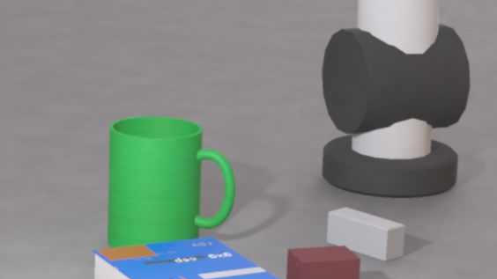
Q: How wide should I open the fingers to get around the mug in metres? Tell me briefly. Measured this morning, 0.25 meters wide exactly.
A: 0.25 meters
